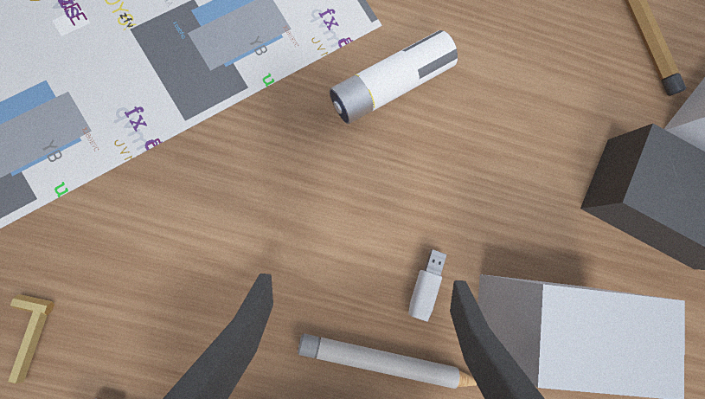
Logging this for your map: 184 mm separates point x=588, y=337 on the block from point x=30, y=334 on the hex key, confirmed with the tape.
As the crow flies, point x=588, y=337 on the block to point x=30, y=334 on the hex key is 184 mm.
